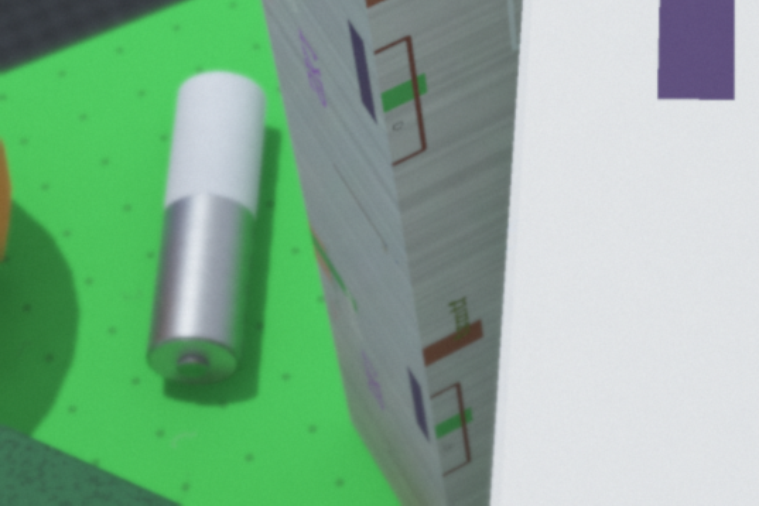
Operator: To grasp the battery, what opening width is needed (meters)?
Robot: 0.014
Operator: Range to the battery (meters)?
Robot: 0.397
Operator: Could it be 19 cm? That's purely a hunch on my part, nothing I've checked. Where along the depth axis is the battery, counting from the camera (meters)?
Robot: 0.397
